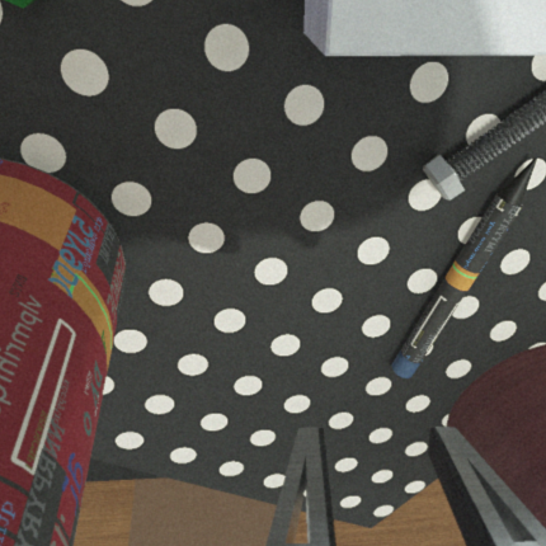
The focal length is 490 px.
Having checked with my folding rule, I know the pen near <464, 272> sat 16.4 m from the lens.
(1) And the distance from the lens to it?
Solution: Roughly 16.4 cm. The 16.4 m figure must have the wrong number or unit.
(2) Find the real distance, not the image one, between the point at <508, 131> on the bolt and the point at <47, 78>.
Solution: about 12.2 cm
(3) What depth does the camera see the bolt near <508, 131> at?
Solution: about 13.5 cm
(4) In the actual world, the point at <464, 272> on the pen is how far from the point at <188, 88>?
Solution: about 10.6 cm
